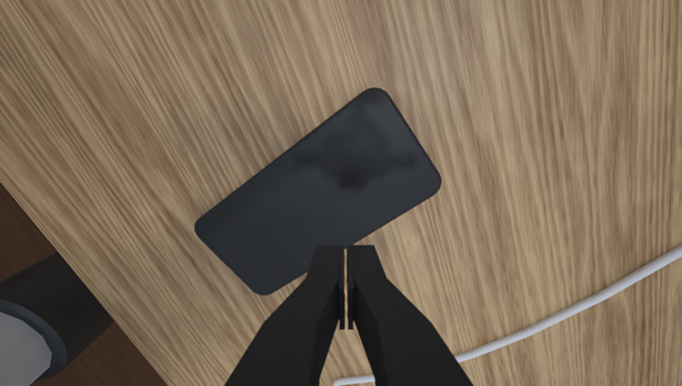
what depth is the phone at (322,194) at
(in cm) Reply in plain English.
The distance from the camera to the phone at (322,194) is 16.7 centimetres.
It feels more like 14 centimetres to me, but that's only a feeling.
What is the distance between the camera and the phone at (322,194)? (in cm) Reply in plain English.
The depth of the phone at (322,194) is 16.7 centimetres.
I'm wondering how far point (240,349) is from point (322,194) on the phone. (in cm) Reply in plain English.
The direct distance between point (322,194) on the phone and point (240,349) works out to 16.6 centimetres.
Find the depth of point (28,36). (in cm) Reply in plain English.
The depth of point (28,36) is 15.2 centimetres.
